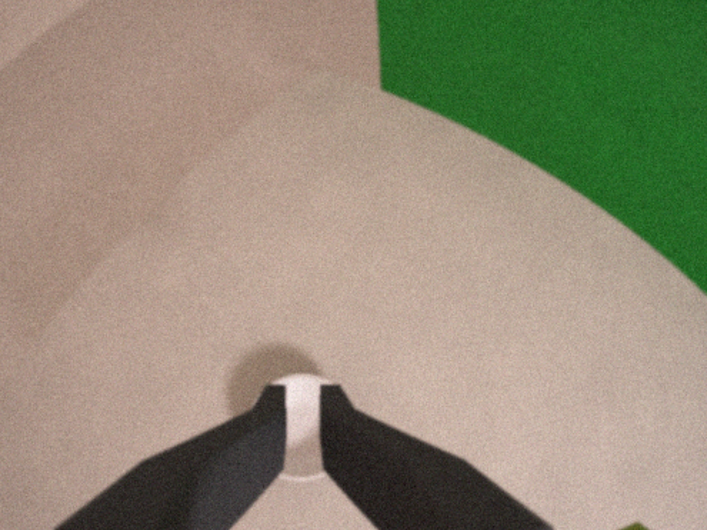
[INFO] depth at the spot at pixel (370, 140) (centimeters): 40
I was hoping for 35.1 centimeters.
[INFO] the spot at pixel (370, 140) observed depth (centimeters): 40
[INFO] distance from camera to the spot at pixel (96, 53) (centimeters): 186.9
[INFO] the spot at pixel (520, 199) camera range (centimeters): 35.7
